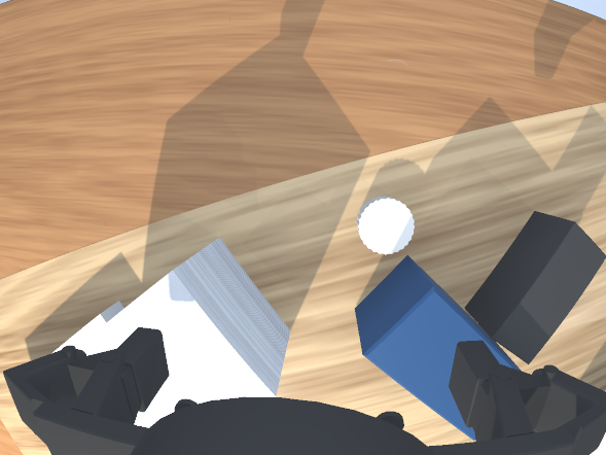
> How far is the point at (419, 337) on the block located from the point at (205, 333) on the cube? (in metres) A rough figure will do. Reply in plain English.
~0.08 metres
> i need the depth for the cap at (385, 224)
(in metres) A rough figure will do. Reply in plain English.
Roughly 0.16 metres.
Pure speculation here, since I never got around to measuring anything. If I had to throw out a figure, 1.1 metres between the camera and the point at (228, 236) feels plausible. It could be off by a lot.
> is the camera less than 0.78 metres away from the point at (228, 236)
Yes
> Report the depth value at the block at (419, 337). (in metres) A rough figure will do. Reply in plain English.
That's 0.13 metres.
